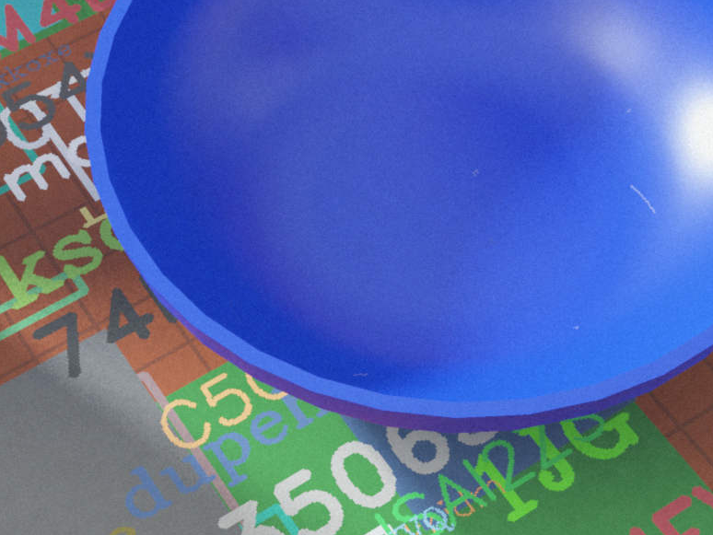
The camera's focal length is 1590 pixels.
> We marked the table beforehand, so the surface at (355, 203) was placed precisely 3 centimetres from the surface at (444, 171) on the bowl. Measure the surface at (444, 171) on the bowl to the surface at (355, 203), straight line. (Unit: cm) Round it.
3 centimetres.
